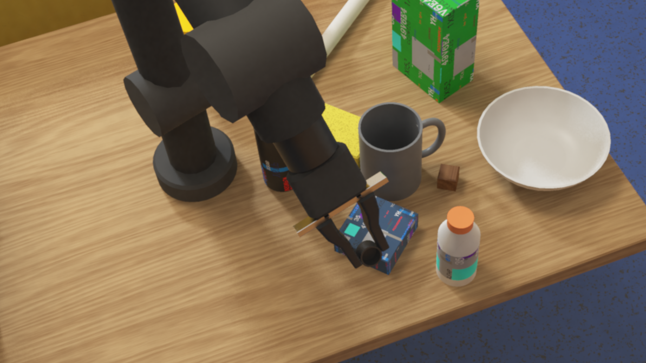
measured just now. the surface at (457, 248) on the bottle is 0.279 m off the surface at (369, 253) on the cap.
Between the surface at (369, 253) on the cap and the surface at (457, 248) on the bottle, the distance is 0.279 m.
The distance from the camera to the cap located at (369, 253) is 1.117 m.
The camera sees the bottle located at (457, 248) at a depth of 1.36 m.
